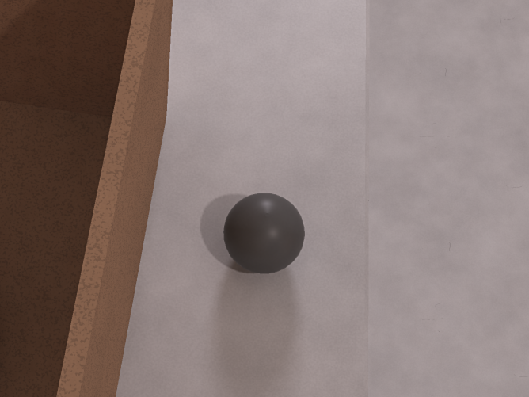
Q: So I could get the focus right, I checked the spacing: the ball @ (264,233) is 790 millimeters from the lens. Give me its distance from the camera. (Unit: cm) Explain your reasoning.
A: Distance = 79.0 cm, as given
No estimate is needed, so the answer is 79.0 cm.
